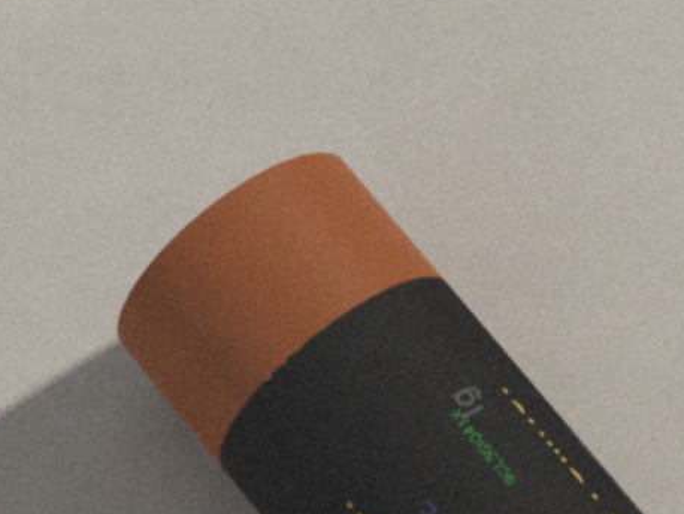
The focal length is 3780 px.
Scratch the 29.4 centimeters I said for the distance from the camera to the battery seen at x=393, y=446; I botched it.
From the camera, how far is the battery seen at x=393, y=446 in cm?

The camera is 40.7 centimeters from the battery seen at x=393, y=446.

